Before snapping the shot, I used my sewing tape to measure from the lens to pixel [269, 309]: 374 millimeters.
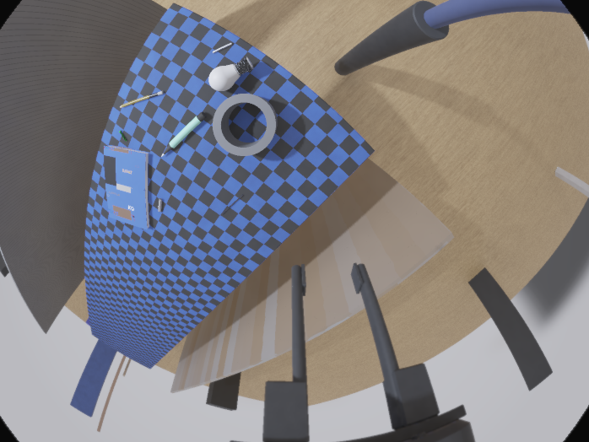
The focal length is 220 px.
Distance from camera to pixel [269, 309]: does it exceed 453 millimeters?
no
